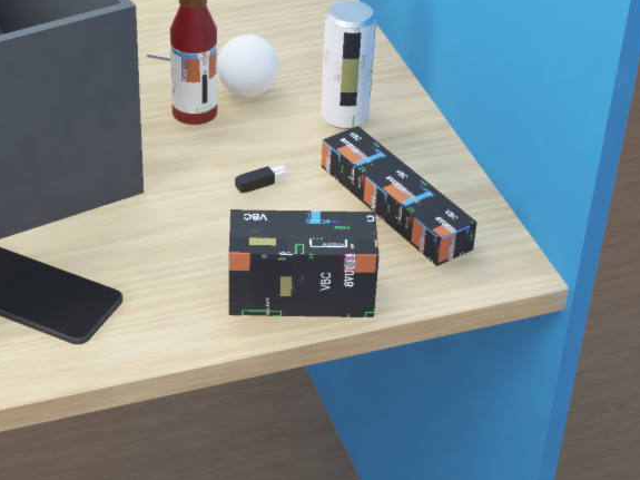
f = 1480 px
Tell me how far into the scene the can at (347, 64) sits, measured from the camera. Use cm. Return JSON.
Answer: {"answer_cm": 155}
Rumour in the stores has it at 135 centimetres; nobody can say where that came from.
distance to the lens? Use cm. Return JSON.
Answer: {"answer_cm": 155}
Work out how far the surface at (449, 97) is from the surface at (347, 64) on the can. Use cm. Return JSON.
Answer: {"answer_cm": 13}
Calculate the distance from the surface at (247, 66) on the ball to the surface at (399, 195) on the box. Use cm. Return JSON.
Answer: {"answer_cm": 26}
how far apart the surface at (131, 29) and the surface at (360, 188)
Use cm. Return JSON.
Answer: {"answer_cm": 29}
